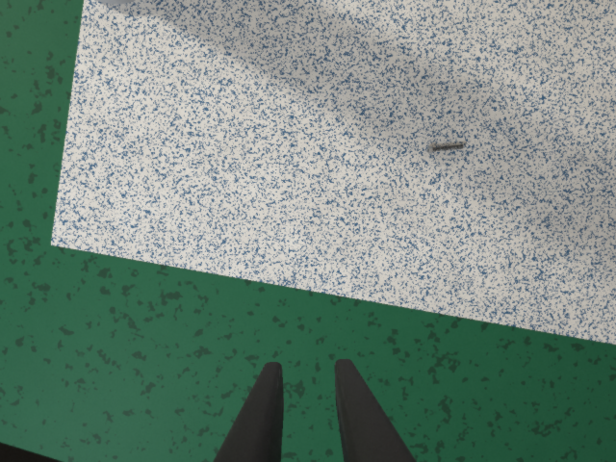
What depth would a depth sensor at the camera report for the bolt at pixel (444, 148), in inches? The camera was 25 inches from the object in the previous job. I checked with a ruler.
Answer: The camera is 14.7 inches from the bolt at pixel (444, 148).
